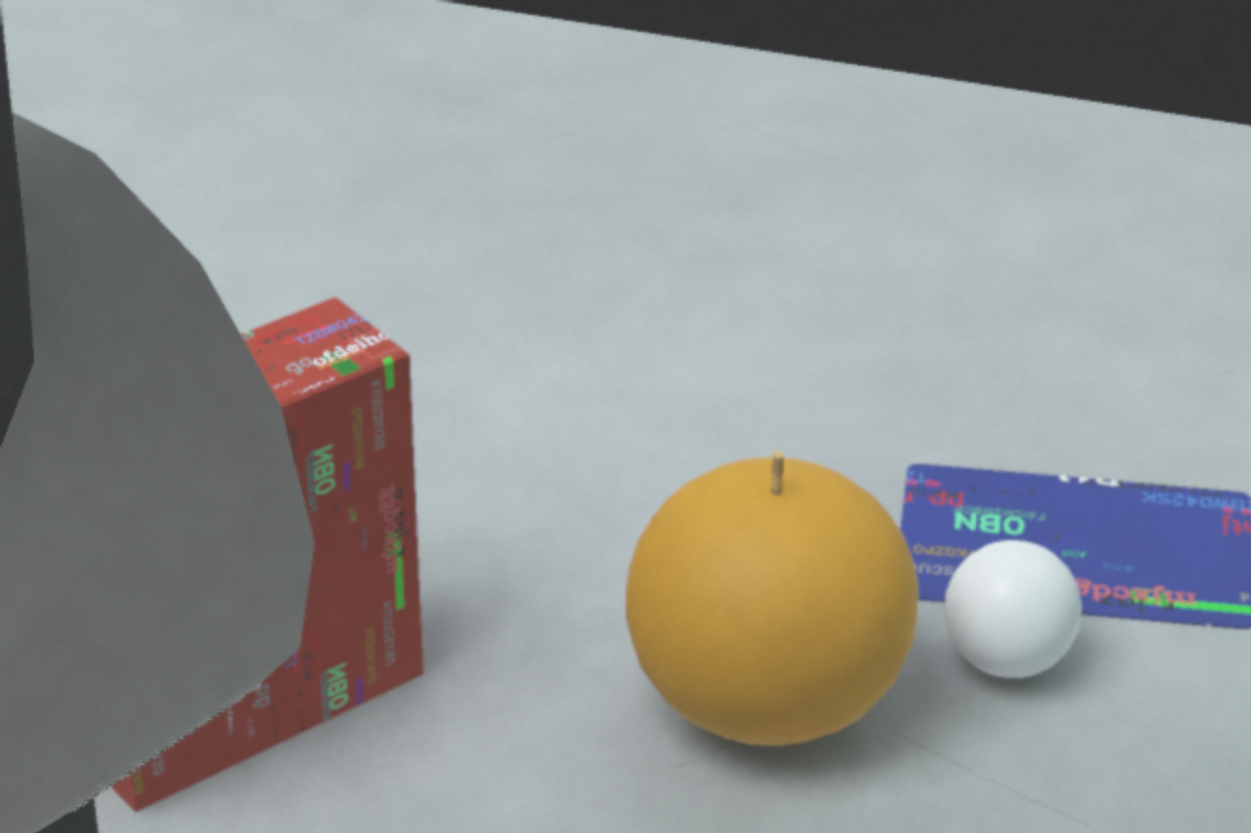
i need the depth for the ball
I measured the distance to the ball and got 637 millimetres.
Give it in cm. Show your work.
Distance from the camera ≈ 63.7 cm (your figure)
So the depth is 63.7 cm.
